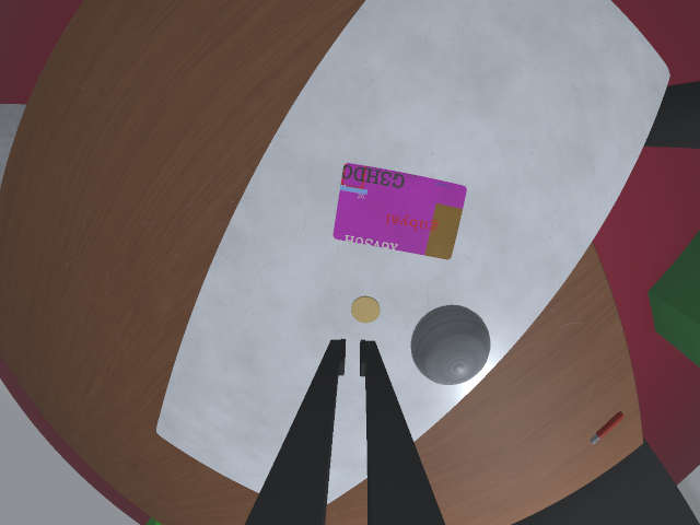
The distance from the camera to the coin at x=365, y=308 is 23.1 centimetres.
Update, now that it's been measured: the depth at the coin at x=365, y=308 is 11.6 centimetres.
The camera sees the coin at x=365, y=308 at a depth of 11.6 centimetres.
